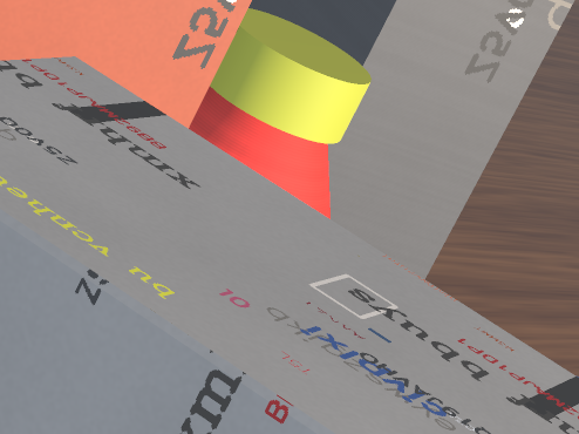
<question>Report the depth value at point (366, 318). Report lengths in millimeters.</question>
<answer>Point (366, 318) sits 284 millimetres from the camera.</answer>
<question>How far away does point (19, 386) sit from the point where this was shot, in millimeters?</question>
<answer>The depth of point (19, 386) is 260 millimetres.</answer>
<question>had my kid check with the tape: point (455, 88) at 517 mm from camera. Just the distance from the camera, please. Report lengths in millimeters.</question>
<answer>Seen from the camera, point (455, 88) lies at a depth of 517 millimetres.</answer>
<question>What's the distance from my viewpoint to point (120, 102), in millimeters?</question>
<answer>The camera sees point (120, 102) at a depth of 296 millimetres.</answer>
